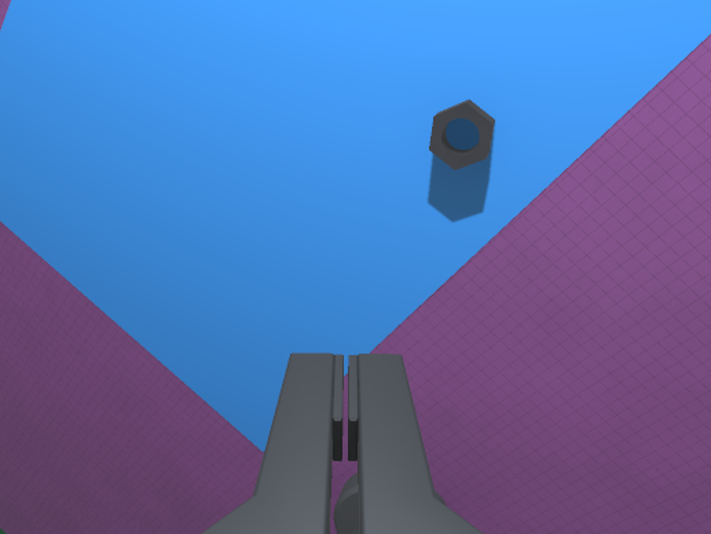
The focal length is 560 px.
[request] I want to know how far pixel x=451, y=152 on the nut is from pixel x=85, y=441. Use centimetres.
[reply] roughly 43.9 cm
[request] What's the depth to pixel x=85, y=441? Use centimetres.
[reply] roughly 52.5 cm
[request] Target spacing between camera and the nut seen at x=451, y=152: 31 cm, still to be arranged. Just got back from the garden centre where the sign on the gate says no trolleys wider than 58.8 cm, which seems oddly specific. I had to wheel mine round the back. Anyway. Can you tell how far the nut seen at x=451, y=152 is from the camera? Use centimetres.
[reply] roughly 31.2 cm
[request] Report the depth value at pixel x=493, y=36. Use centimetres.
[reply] roughly 29.5 cm
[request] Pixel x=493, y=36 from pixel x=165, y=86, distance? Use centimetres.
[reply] roughly 20.8 cm
